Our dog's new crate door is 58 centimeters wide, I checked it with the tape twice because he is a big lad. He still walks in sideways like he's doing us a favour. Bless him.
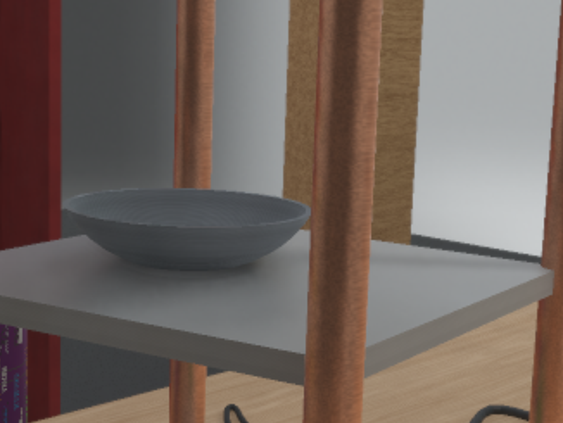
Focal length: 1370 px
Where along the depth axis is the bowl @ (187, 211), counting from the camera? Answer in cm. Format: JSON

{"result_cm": 70}

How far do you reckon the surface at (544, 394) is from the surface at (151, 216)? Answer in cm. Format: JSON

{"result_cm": 22}

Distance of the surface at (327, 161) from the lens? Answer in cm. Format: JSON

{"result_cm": 47}

